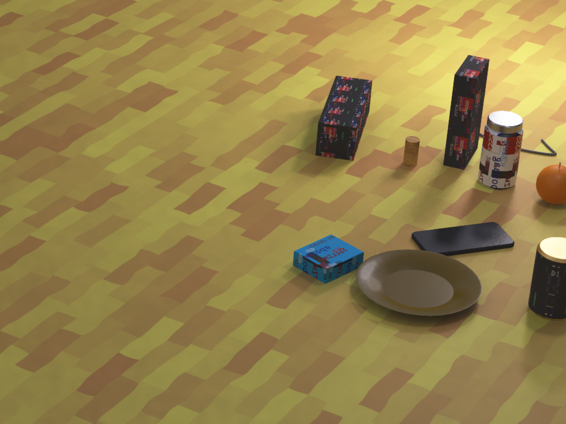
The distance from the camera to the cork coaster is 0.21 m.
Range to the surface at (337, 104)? 3.13 m
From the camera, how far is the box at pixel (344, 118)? 3.08 m
